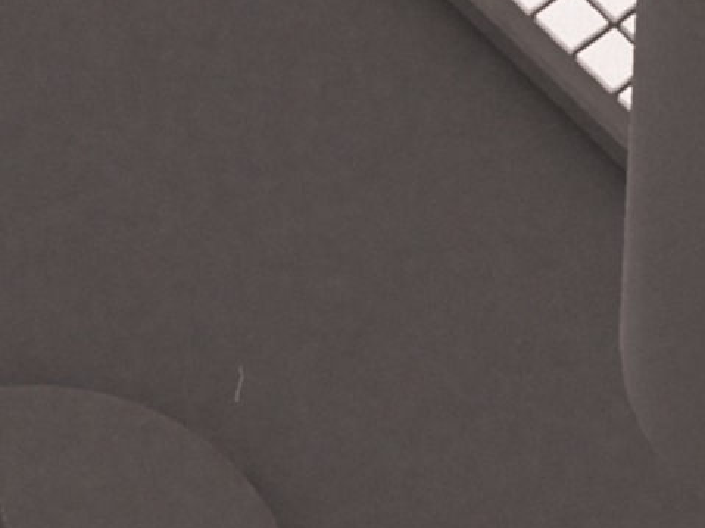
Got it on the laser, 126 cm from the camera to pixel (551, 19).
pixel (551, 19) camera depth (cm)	126
